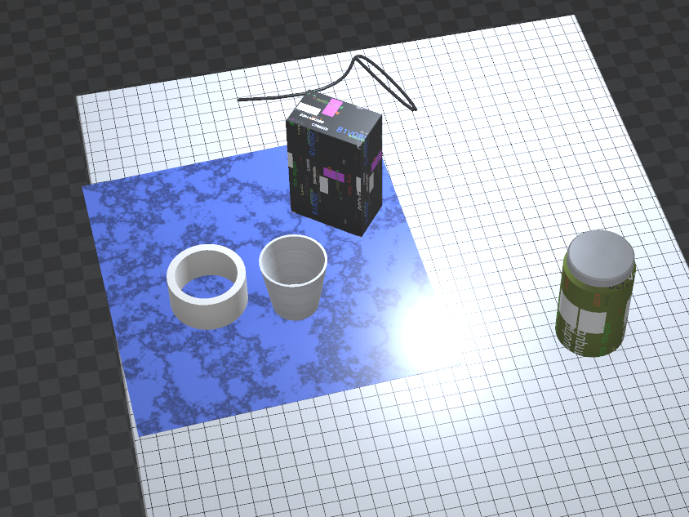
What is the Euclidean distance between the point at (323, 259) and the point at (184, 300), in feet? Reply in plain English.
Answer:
Taking depth into account, the point at (323, 259) and the point at (184, 300) are 0.6 feet apart.
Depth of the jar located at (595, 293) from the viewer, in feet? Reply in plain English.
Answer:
The camera sees the jar located at (595, 293) at a depth of 6.5 feet.
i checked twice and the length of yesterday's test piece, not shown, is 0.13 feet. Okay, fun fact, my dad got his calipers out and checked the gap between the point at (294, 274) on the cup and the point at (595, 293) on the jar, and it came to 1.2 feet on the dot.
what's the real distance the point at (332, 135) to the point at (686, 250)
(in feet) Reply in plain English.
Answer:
Going straight from the point at (332, 135) to the point at (686, 250) covers 4.6 feet.
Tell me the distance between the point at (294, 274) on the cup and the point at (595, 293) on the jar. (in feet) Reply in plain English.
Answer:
Measured point to point, the point at (294, 274) on the cup and the point at (595, 293) on the jar are 1.2 feet apart.
